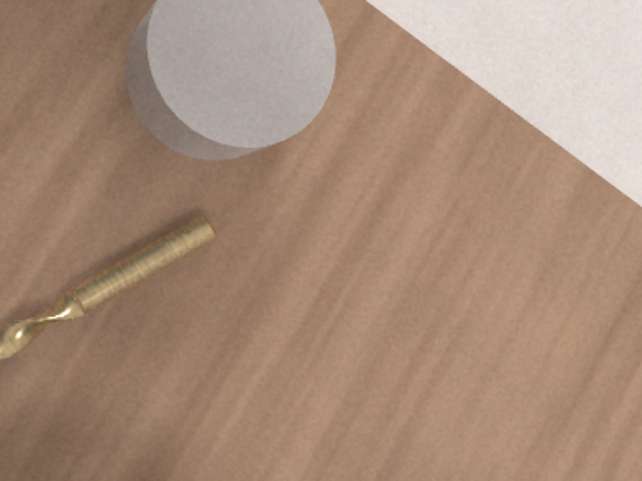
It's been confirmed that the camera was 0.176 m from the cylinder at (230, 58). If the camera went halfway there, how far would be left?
That would be 0.088 m.
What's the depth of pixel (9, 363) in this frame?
The camera is 0.19 m from pixel (9, 363).
